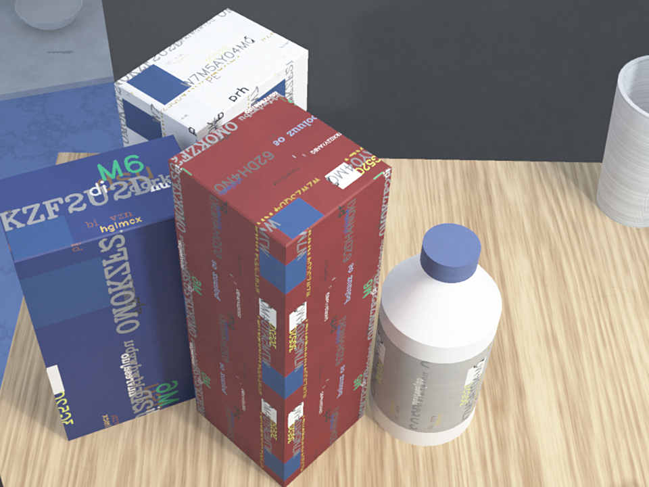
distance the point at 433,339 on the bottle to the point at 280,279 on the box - 12 centimetres
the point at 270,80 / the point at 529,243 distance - 25 centimetres
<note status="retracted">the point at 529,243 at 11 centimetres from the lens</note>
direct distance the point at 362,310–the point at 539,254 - 23 centimetres
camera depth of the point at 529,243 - 71 centimetres
